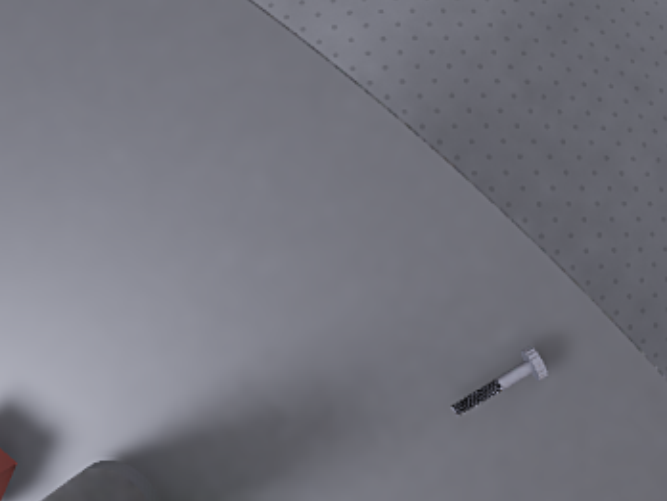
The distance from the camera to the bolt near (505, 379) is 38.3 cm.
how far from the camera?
38.3 cm
